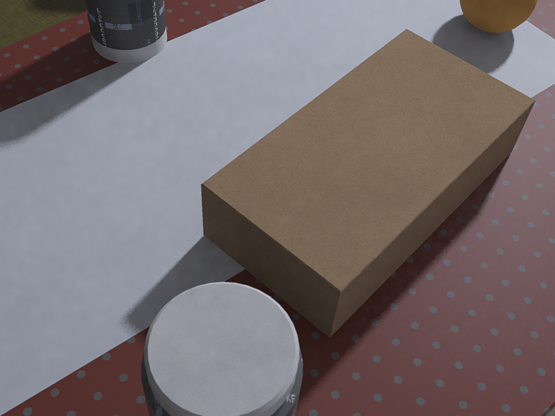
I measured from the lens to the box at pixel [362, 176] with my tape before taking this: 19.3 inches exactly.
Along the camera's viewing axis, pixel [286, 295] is 19.2 inches out.
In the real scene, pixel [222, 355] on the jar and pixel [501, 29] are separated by 18.9 inches, point to point.
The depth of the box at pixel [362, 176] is 19.3 inches.
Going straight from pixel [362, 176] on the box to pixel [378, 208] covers 1.2 inches.
